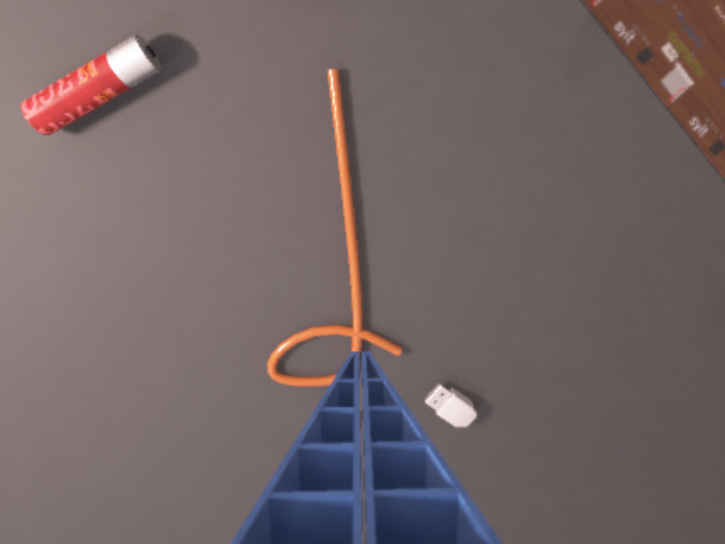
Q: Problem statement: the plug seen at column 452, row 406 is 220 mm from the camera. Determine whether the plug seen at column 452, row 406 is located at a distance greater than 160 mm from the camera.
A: yes
